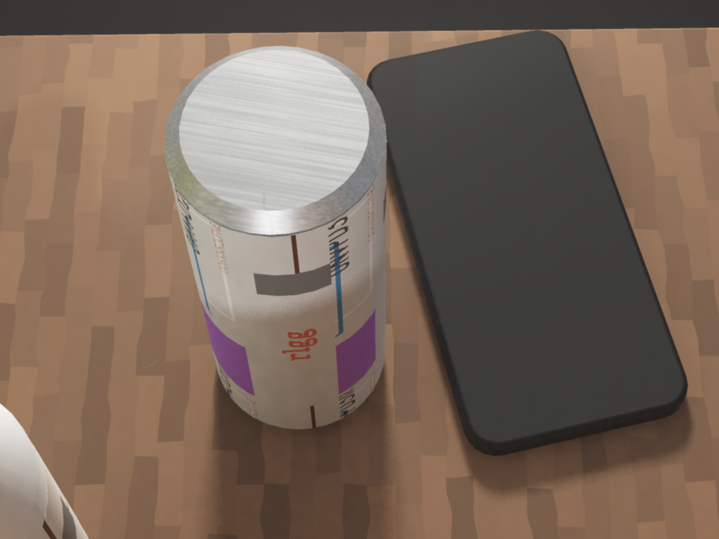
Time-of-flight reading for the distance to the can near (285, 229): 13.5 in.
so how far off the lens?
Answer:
13.5 in.
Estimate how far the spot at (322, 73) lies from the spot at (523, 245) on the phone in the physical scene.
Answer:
5.6 in.
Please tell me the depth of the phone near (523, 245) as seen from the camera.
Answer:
18.9 in.
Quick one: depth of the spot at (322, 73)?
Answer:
14.1 in.
